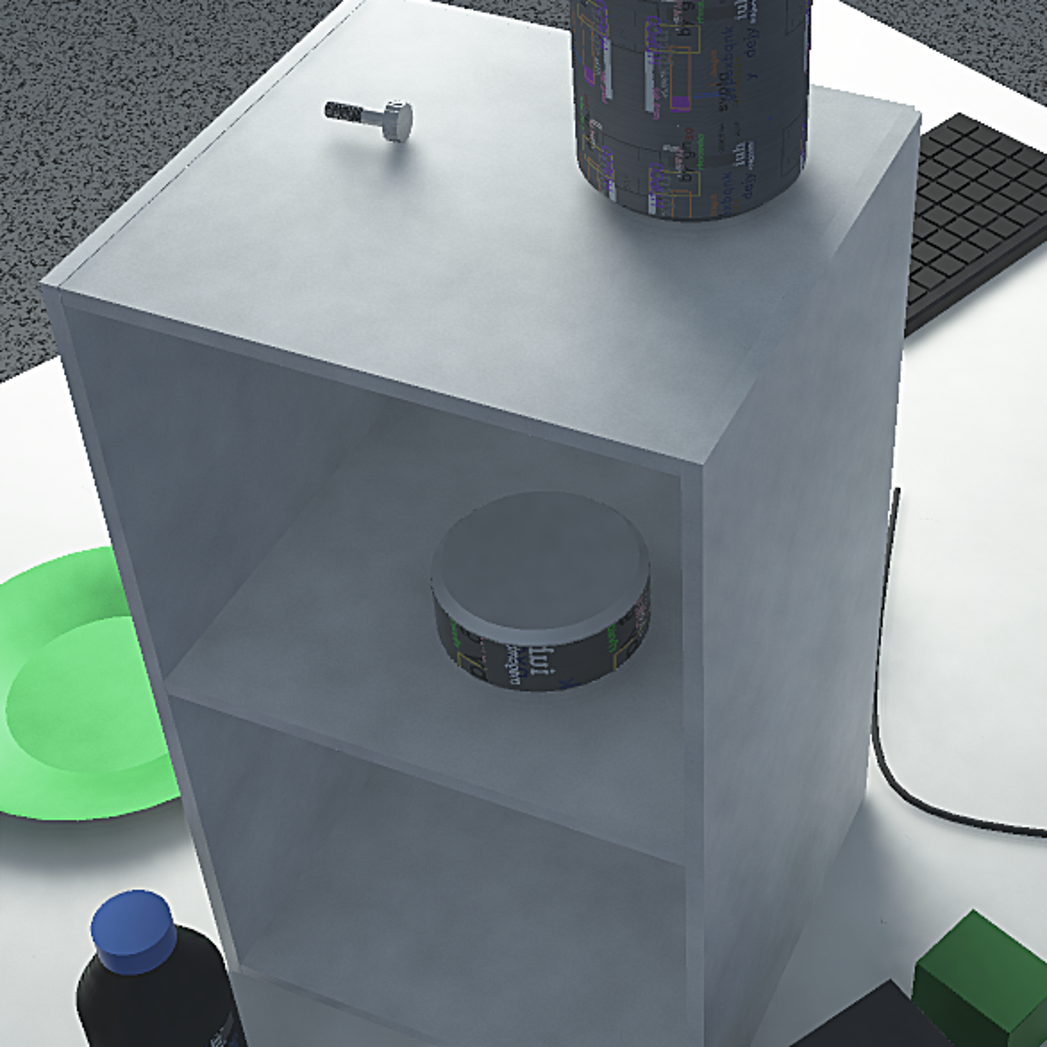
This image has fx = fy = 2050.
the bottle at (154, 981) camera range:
0.783 m.
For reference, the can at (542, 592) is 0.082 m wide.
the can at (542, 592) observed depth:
0.775 m.
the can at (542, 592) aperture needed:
0.082 m.
